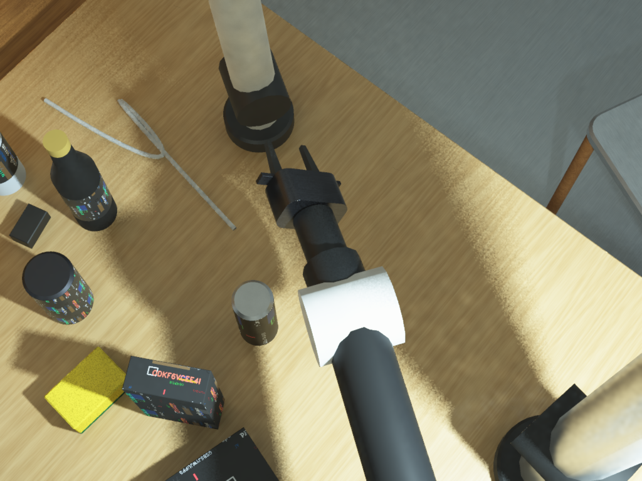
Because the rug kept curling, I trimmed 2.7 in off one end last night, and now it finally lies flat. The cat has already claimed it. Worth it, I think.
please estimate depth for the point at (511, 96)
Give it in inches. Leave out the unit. 97.9
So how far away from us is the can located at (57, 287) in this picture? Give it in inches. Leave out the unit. 49.1
